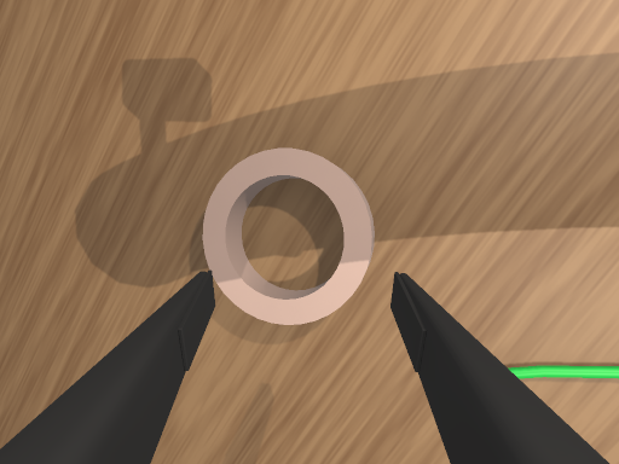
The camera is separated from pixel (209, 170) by 24.7 cm.
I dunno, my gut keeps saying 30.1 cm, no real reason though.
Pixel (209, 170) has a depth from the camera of 24.7 cm.
